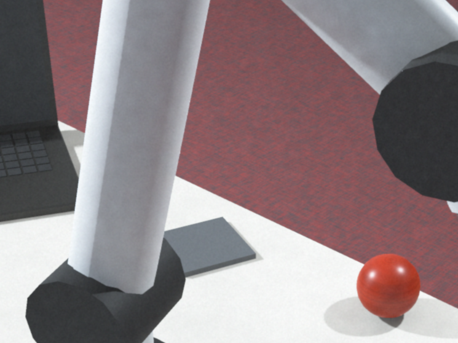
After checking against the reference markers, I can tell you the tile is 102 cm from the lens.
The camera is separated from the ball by 92 cm.
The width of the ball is 5 cm.
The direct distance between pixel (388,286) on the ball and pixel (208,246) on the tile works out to 19 cm.
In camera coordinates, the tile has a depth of 102 cm.
